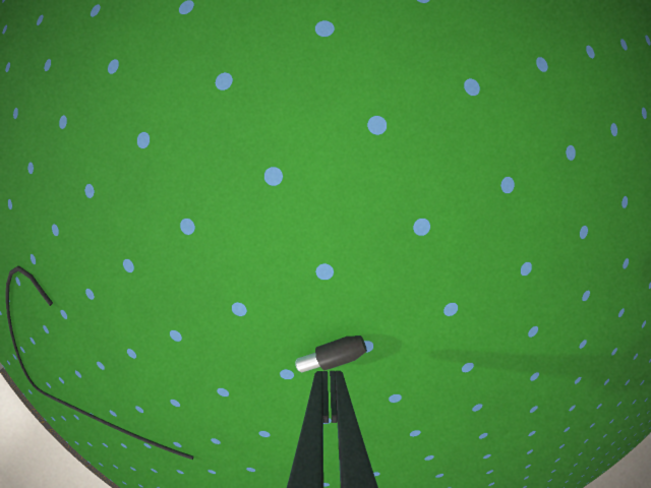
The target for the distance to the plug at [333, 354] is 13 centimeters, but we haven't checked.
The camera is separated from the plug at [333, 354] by 13.7 centimeters.
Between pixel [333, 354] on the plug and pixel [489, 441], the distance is 19.4 centimeters.
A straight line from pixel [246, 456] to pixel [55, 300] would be 20.1 centimeters long.
